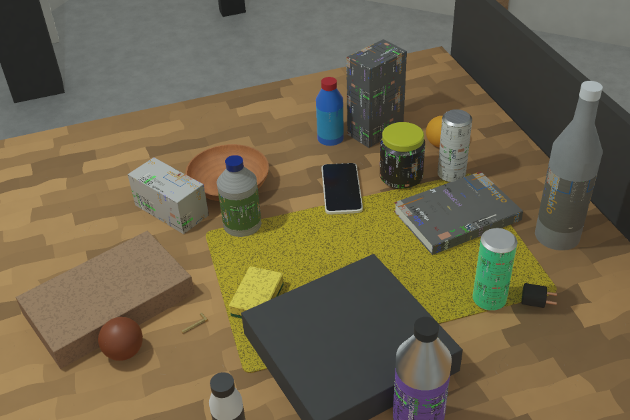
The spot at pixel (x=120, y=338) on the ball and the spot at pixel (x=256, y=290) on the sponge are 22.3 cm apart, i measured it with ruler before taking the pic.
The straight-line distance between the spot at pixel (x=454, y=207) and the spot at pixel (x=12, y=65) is 246.1 cm.
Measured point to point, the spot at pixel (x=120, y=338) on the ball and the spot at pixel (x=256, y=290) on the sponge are 22.3 cm apart.
